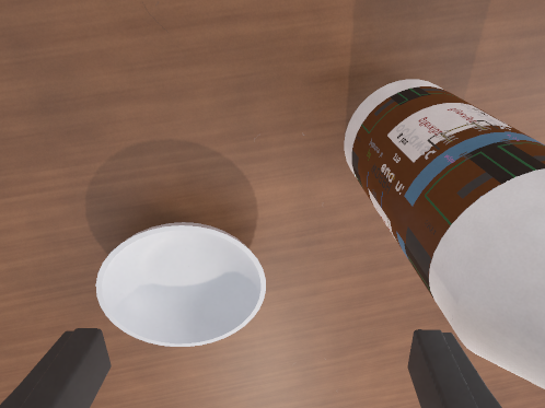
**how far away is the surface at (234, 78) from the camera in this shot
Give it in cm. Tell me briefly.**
Roughly 18.9 cm from the viewpoint.

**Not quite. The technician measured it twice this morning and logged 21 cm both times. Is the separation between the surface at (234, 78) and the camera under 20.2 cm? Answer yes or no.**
no

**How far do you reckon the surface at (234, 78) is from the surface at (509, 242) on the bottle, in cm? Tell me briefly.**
I get 15.7 cm.

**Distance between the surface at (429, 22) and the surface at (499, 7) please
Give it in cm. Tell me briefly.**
I get 4 cm.

